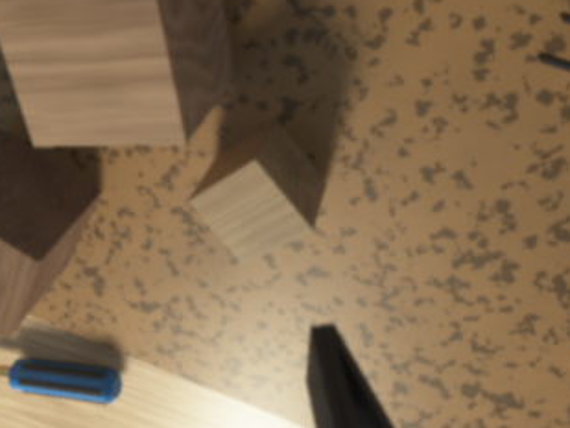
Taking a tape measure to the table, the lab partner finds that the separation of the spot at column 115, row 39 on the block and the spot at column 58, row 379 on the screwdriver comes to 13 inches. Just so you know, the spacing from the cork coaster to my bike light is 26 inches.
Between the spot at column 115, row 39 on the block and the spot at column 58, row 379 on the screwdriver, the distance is 13 inches.
